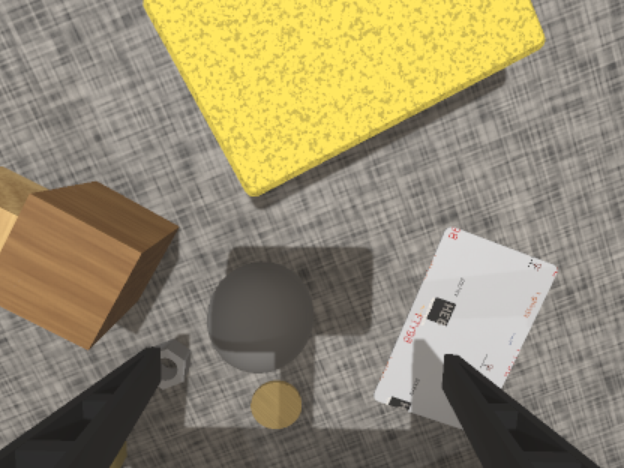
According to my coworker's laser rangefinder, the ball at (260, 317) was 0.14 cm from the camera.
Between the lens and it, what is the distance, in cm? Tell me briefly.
I think there's been a mix-up: it looks like 12.5 cm, not 0.14 cm.

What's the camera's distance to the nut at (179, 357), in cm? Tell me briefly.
16 cm or so.

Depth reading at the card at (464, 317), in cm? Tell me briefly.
It's about 16.9 cm away.

